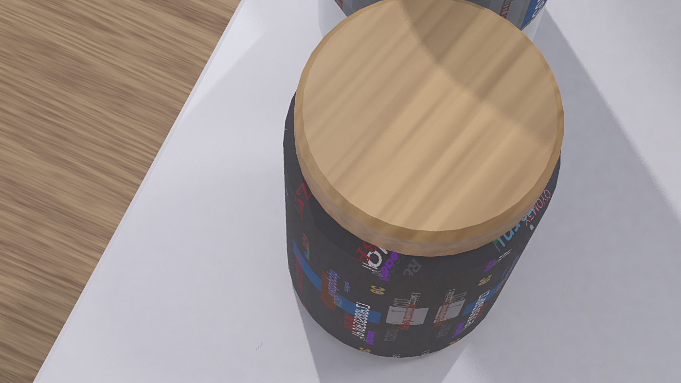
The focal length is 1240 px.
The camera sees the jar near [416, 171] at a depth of 28.8 centimeters.
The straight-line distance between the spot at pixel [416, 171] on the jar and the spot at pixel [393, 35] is 3.6 centimeters.
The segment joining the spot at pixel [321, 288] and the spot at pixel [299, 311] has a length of 4.8 centimeters.
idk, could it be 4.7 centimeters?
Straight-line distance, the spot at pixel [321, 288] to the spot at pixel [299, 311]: 4.8 centimeters.
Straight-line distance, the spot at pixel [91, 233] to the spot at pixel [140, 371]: 77.8 centimeters.
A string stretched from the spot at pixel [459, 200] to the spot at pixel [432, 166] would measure 1 centimeter.
